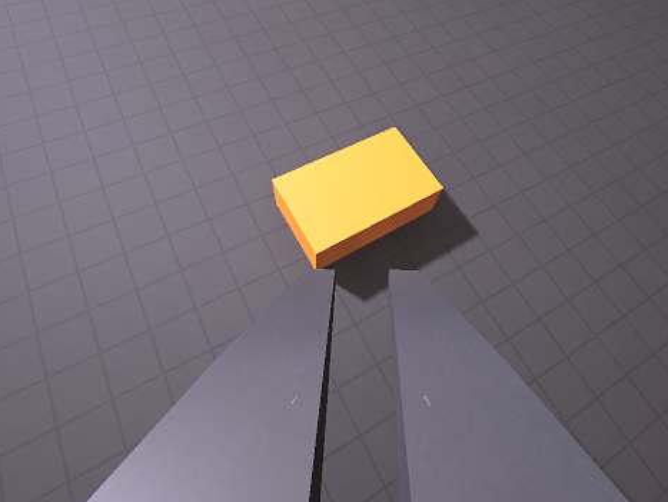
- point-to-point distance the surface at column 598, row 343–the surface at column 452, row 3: 18.7 cm
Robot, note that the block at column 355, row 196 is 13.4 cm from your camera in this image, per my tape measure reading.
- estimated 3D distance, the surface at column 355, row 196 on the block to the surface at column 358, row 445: 7.7 cm
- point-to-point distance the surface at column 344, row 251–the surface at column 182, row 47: 12.7 cm
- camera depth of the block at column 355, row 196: 13.4 cm
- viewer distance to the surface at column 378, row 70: 18 cm
